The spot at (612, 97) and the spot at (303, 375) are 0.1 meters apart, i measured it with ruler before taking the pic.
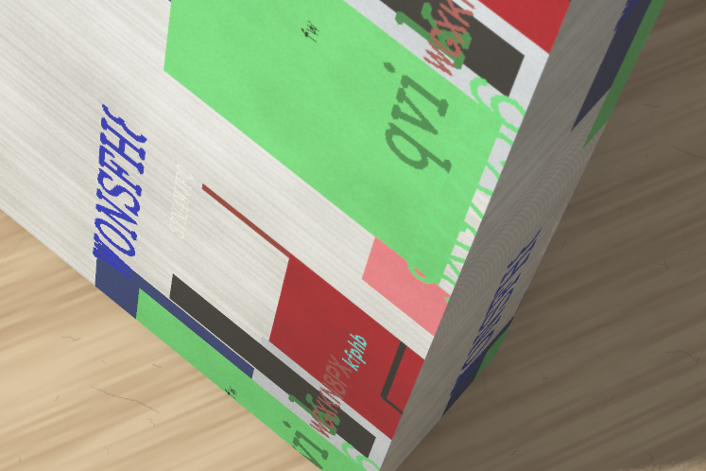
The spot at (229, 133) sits 0.399 meters from the camera.
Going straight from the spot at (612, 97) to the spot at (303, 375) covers 0.1 meters.
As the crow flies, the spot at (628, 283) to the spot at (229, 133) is 0.15 meters.
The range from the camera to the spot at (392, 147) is 0.362 meters.
